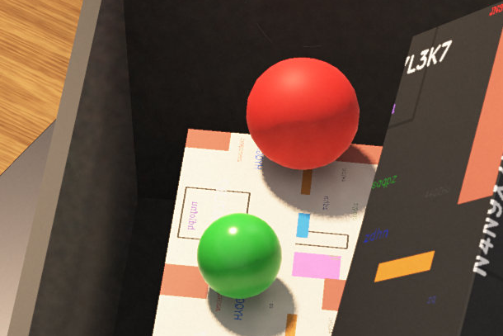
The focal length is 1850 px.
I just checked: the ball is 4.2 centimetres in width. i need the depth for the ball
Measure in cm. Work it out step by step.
Physical span ≈ 4.2 cm (your figure)
Endpoints: (197, 255), (281, 255)
Apparent span = 281 - 197 = 84 px
Depth = focal length × physical span / apparent span = 1850 × 4.2 / 84 = 92.5 cm
